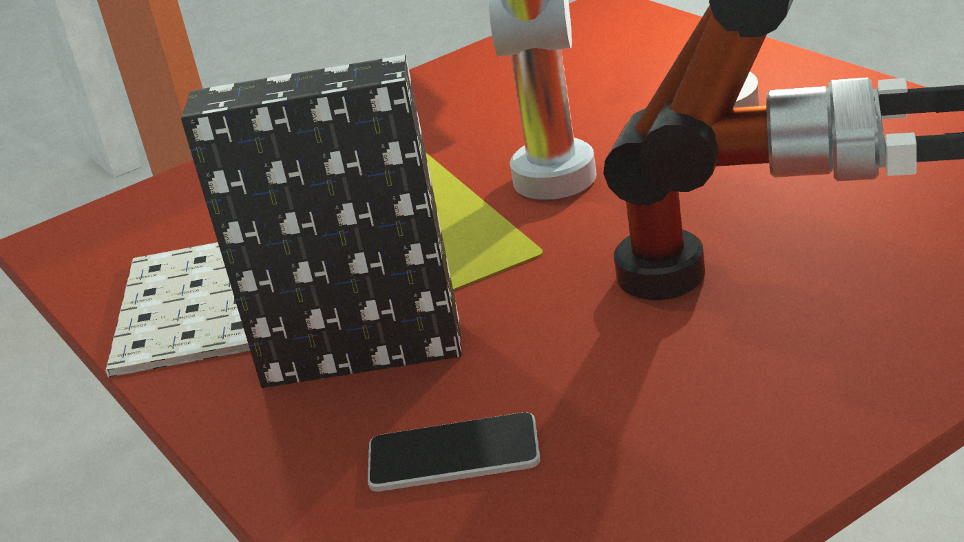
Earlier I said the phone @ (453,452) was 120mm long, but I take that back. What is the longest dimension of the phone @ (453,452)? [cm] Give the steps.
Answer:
Distance from the camera ≈ 116.0 cm
Edge pixels: (368, 464), (537, 438)
Span in pixels = √((537 − 368)² + (464 − 438)²) = 171 px
Focal length ≈ 1390 px
Real span = distance from the camera × span in pixels / focal length = 116.0 × 171 / 1390 = 14.3 cm
